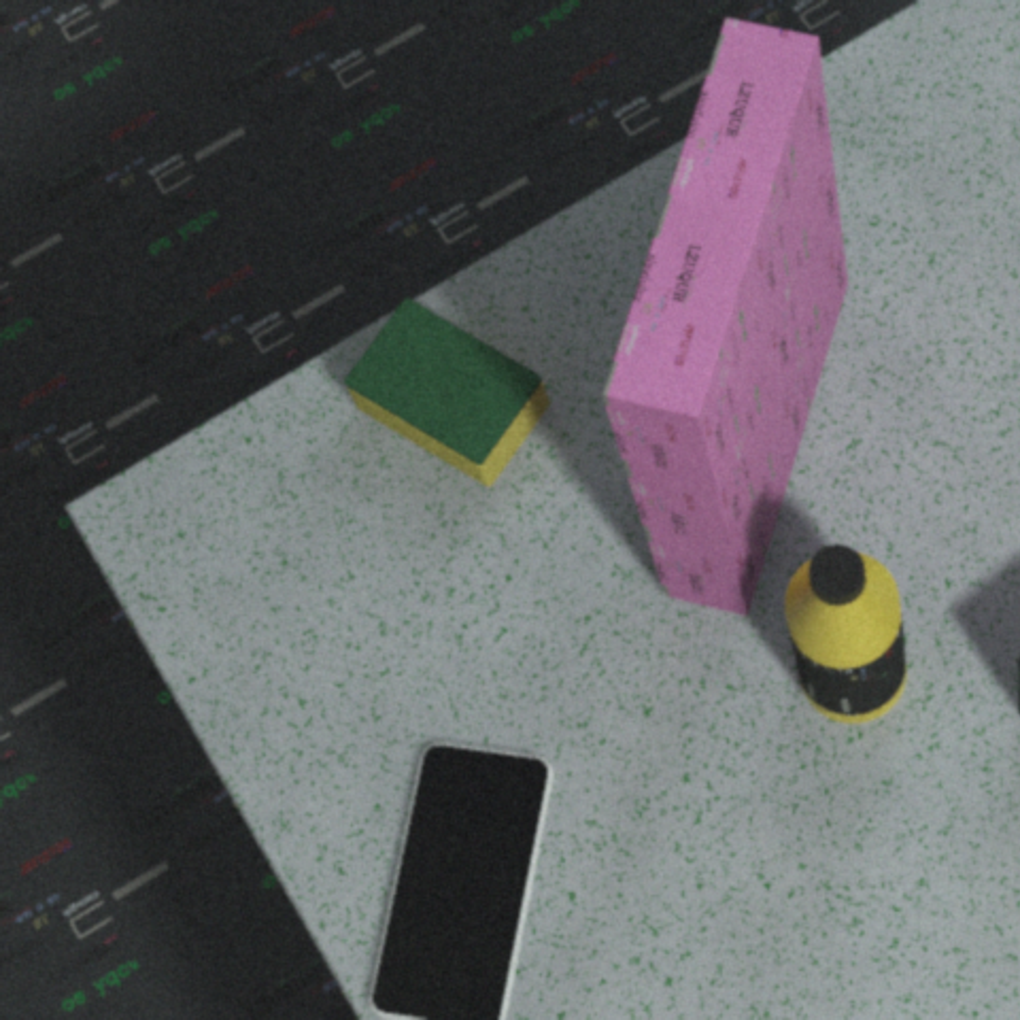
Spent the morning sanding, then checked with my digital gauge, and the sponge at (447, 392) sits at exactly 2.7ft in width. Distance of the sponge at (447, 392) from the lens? 6ft
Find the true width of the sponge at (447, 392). I think there's been a mix-up: it looks like 0.2ft, not 2.7ft.
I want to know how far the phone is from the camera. 5.8ft
